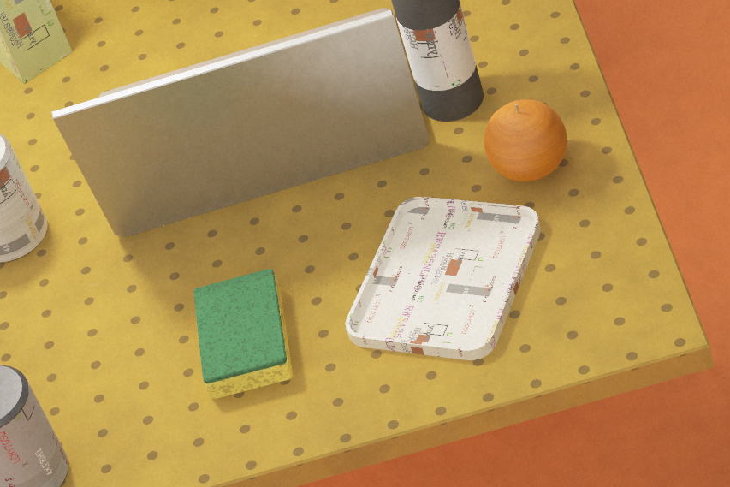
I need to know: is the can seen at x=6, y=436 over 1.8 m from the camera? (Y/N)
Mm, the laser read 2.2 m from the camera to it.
Y

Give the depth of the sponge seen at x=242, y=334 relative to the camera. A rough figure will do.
2.3 m

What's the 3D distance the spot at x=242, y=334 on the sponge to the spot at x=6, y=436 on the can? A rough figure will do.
0.3 m

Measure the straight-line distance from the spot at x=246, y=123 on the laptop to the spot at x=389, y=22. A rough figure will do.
0.2 m

